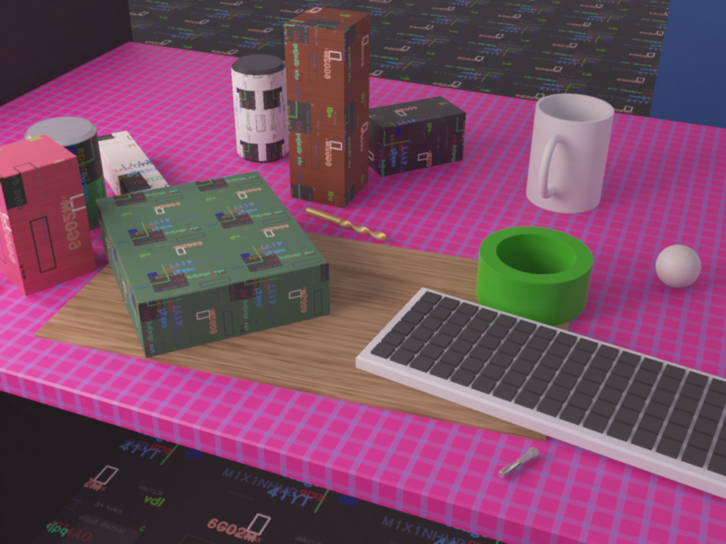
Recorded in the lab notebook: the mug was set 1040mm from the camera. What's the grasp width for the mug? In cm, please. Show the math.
Distance from the camera ~ 104.0 cm (your figure)
Endpoints: (531, 147), (606, 159)
Apparent size = sqrt((606 - 531)**2 + (159 - 147)**2) = 76 px
Focal length ~ 920 px
Physical size = distance from the camera * apparent size / focal length = 104.0 * 76 / 920 = 8.6 cm
